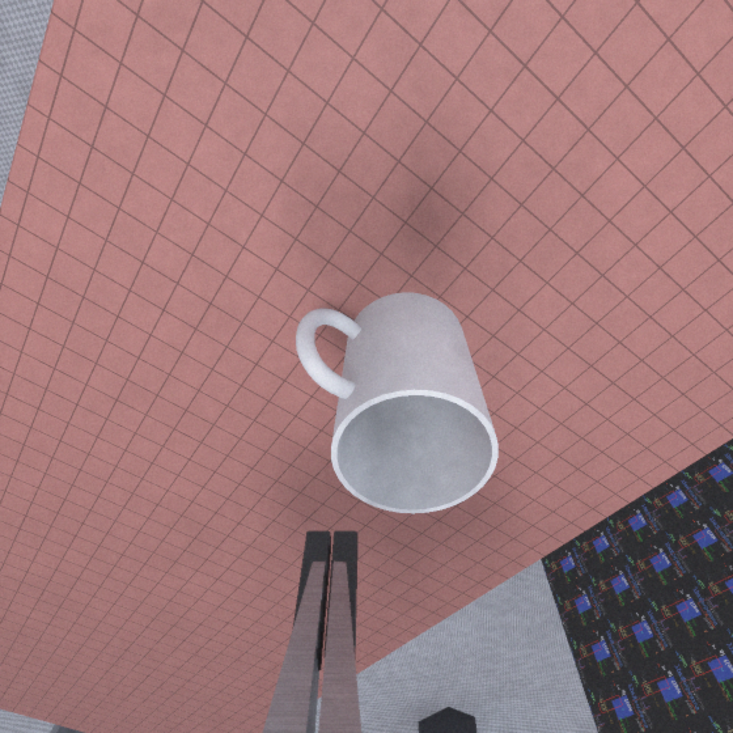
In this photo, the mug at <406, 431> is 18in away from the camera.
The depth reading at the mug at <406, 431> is 18in.
